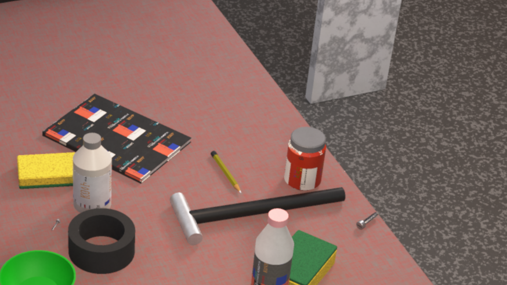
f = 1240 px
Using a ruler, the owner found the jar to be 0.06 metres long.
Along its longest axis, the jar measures 0.06 metres.
